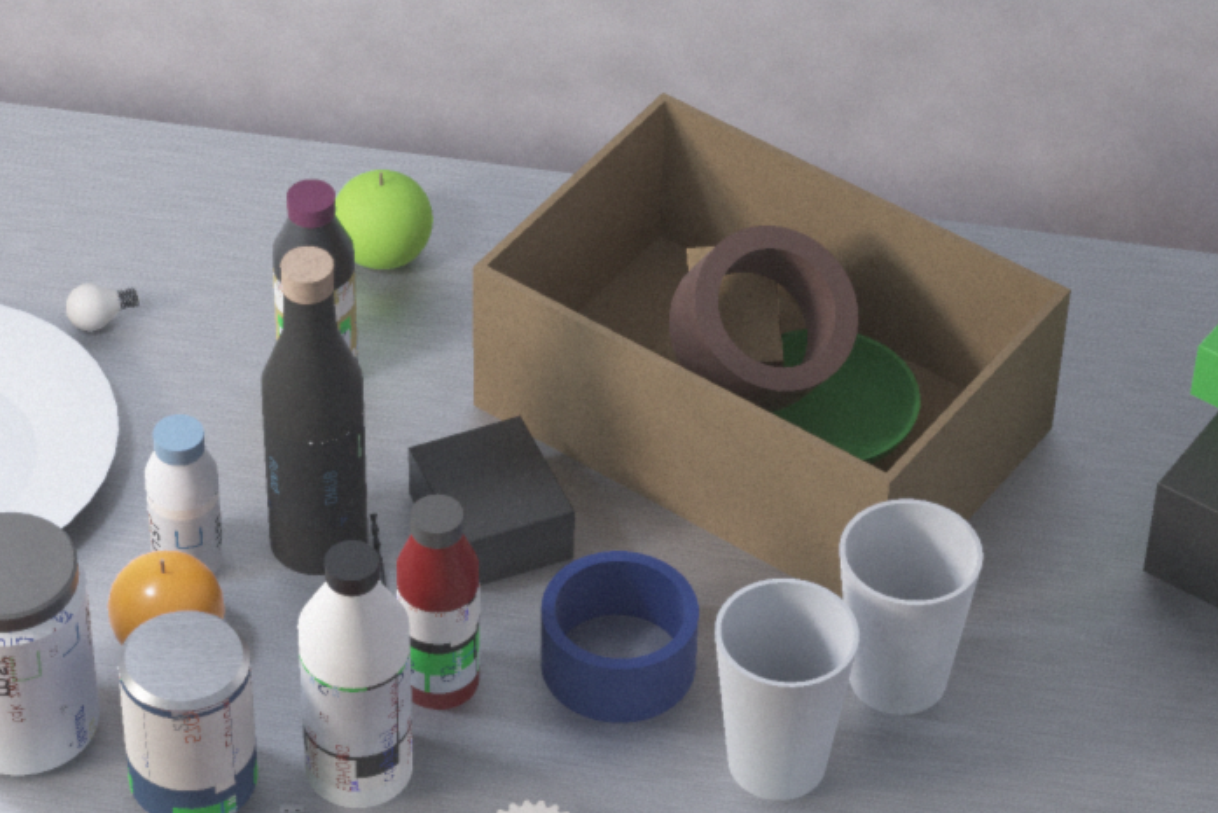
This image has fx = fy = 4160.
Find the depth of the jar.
~2.32 m
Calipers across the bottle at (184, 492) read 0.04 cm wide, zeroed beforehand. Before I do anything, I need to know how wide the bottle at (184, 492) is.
0.04 cm can't be right. It looks like about 0.04 m.
